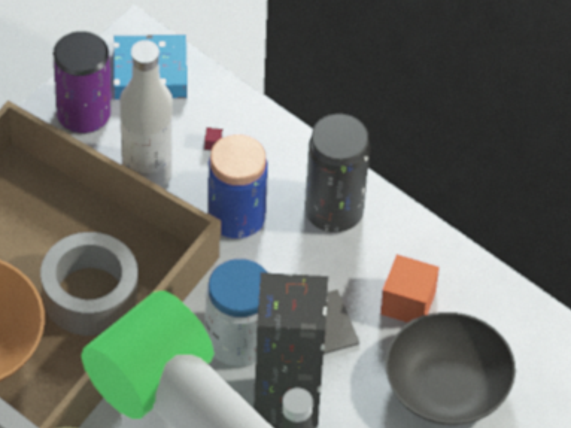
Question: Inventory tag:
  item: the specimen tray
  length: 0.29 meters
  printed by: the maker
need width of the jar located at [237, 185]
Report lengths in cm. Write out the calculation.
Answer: Distance ≈ 346.6 cm
Opposite edges: (207, 186), (266, 186)
Size in the image = 266 − 207 = 59 px
Focal length ≈ 3050 px
True size = distance × size in the image / focal length = 346.6 × 59 / 3050 = 6.7 cm
